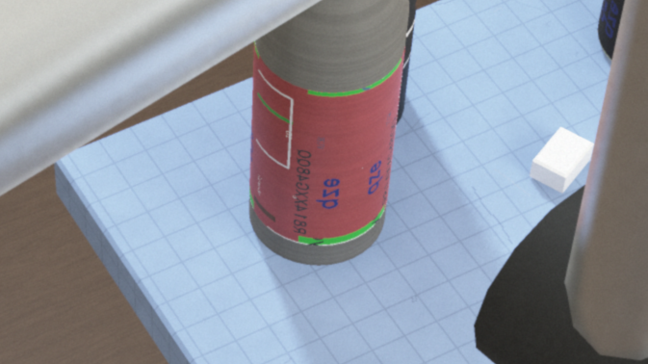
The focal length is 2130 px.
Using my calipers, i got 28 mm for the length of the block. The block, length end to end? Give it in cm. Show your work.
Physical size = 2.8 cm (as stated)
There's nothing to calculate: the length is 2.8 cm.
